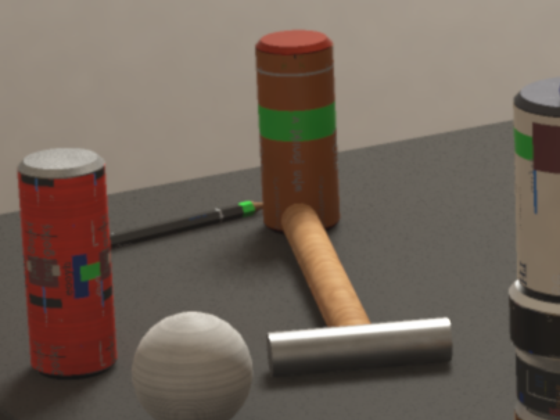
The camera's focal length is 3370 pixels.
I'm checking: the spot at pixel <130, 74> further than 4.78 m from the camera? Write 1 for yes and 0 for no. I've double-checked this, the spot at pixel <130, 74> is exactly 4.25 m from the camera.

0

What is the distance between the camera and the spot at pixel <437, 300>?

1.87 m

